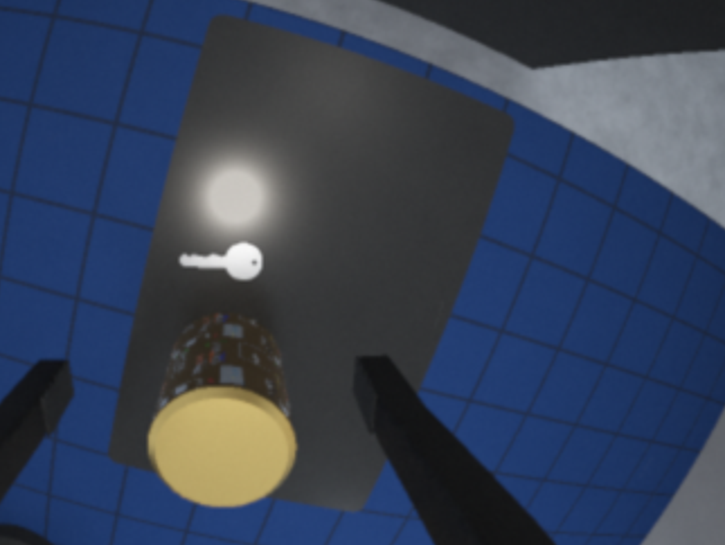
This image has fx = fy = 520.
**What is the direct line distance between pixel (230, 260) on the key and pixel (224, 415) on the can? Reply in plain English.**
Close to 4.6 inches.

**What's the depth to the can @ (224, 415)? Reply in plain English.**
Close to 9.1 inches.

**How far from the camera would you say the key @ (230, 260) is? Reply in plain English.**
Maybe 12.6 inches.

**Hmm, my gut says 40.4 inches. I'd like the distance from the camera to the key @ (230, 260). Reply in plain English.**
12.6 inches.

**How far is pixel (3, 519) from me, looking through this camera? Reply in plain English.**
Close to 13.2 inches.

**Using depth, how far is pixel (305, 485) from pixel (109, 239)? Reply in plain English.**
I'd say 9.2 inches.

